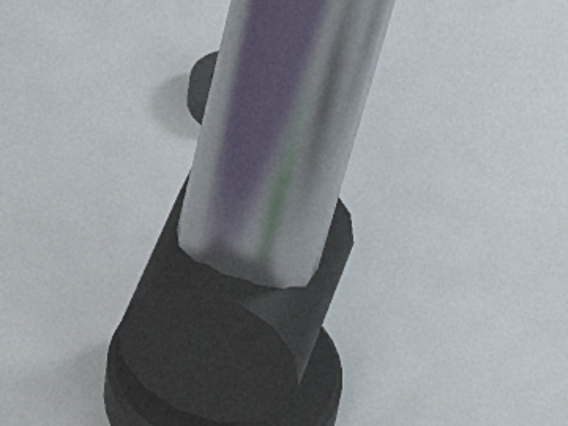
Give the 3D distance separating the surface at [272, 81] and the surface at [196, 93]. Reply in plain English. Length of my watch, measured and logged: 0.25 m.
The surface at [272, 81] and the surface at [196, 93] are 0.39 m apart.

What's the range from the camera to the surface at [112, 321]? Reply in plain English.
The distance from the camera to the surface at [112, 321] is 1.8 m.

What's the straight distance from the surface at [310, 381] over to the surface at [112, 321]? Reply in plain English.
As the crow flies, the surface at [310, 381] to the surface at [112, 321] is 0.13 m.

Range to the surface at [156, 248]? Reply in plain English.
The surface at [156, 248] sits 1.67 m from the camera.

